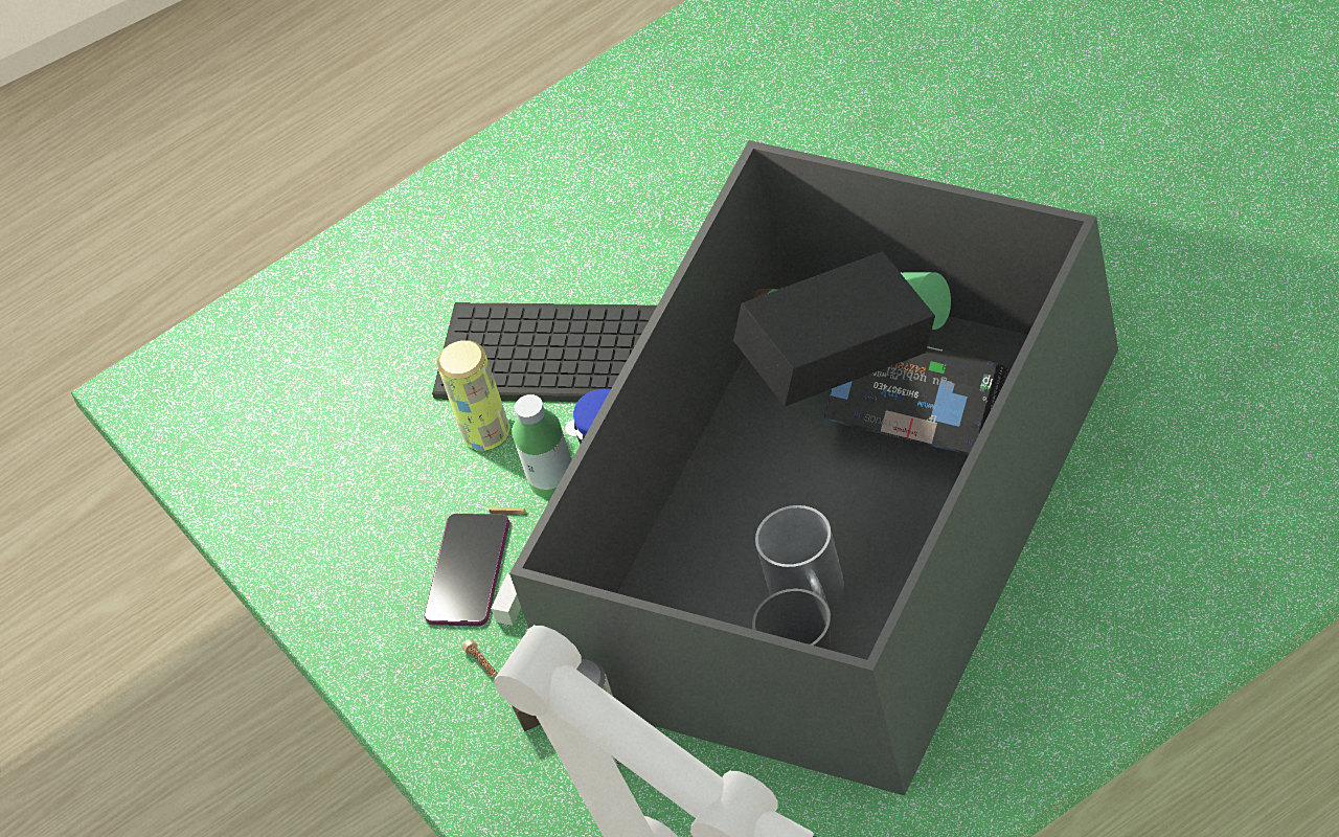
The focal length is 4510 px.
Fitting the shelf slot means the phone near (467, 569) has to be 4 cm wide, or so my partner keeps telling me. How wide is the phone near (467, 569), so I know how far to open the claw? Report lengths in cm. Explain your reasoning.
Distance ≈ 480.8 cm
Endpoints: (437, 562), (497, 576)
Size in pixels = √((497 − 437)² + (576 − 562)²) = 62 px
Physical size = distance × size in pixels / focal length = 480.8 × 62 / 4510 = 6.6 cm
